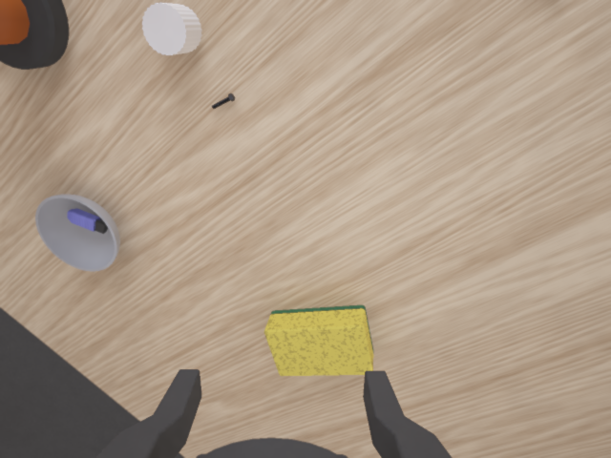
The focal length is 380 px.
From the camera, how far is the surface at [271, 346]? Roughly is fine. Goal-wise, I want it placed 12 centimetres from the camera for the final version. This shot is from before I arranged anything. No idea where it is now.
44 centimetres
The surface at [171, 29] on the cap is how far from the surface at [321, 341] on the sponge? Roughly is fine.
33 centimetres
